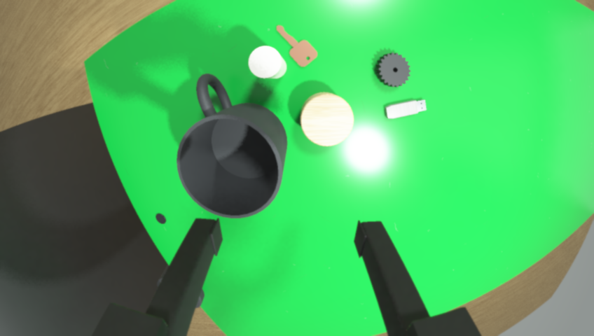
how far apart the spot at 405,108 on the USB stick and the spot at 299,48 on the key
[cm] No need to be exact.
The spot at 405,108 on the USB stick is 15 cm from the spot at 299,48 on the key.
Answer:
15 cm
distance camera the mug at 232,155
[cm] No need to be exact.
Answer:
Approx. 29 cm
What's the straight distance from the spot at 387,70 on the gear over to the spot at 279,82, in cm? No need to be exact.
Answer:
Approx. 13 cm
